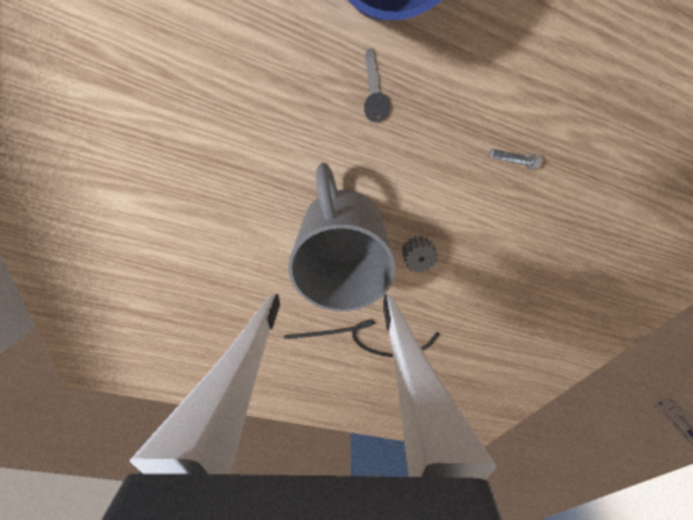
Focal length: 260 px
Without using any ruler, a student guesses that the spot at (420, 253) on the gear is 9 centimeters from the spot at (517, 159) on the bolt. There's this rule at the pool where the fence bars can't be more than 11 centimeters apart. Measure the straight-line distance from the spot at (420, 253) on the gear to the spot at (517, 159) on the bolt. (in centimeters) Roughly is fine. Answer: 12 centimeters
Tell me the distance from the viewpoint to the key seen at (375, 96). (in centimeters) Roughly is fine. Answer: 21 centimeters
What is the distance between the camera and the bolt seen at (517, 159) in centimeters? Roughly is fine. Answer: 23 centimeters
